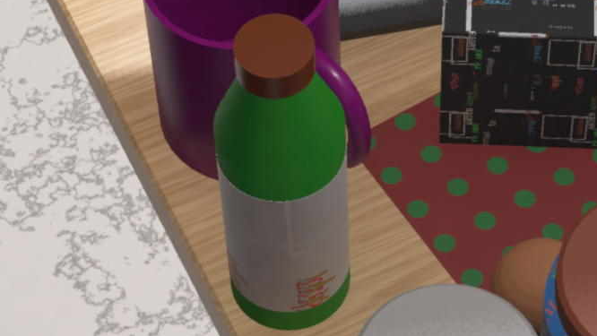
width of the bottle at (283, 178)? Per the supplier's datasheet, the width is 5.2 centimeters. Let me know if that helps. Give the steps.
True span ≈ 5.2 cm (as stated)
Answer: 5.2 cm
